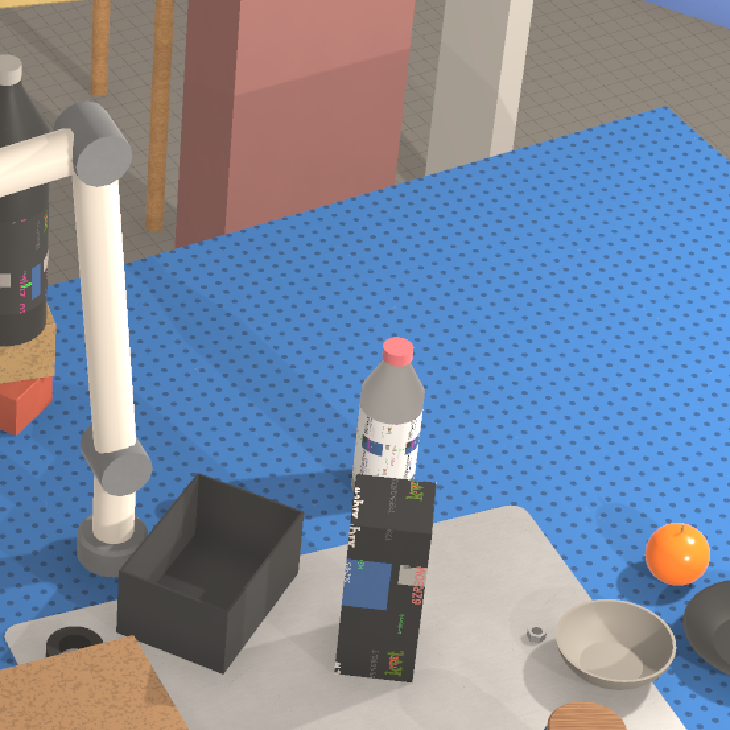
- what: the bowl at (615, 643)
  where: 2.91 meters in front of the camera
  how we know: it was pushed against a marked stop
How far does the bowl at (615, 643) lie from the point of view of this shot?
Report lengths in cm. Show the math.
Depth = 291.0 cm (given)
So the depth is 291.0 cm.
